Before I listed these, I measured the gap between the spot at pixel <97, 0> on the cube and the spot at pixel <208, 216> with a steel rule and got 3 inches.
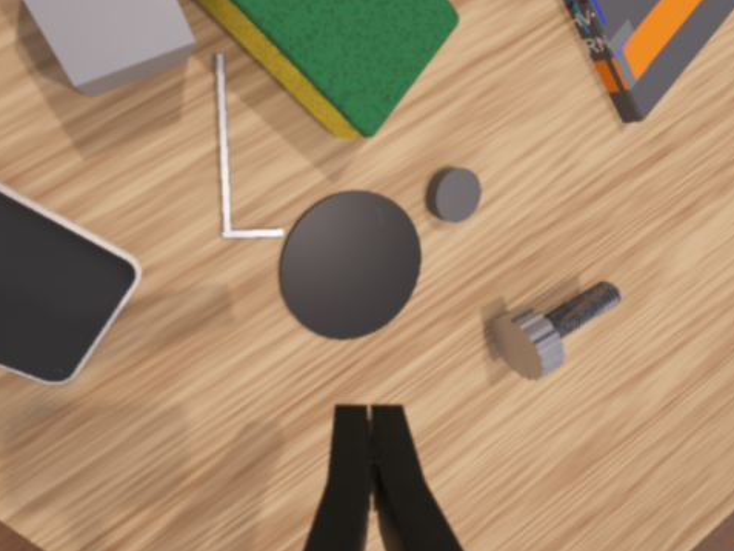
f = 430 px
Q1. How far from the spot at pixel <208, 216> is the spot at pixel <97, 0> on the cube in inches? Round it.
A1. 3 inches

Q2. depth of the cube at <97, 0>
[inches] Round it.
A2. ~4 inches

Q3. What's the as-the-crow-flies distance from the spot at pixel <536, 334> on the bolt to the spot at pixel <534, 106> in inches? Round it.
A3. ~4 inches

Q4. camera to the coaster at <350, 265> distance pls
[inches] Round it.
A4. ~8 inches

